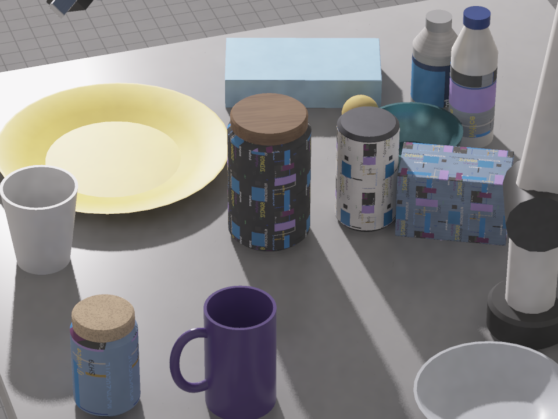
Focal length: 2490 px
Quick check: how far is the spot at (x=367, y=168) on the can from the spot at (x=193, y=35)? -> 1.75 meters
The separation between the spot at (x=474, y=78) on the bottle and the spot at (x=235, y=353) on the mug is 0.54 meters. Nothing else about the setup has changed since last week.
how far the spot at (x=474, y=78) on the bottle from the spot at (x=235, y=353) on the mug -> 0.54 meters
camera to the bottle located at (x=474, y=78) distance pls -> 2.75 meters
